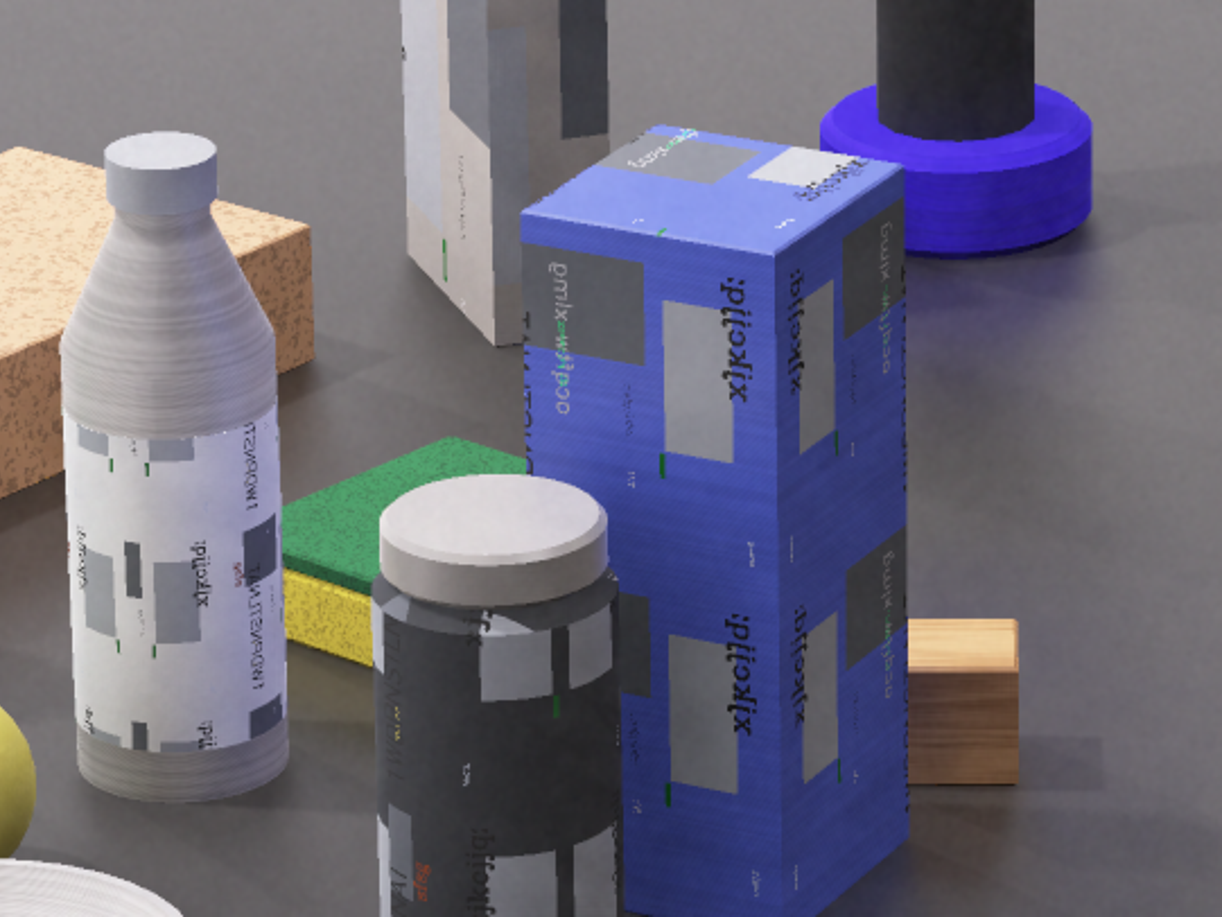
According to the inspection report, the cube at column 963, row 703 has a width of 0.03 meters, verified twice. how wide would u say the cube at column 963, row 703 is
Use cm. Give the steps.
Real size: about 3.0 cm, as given
Answer: 3.0 cm
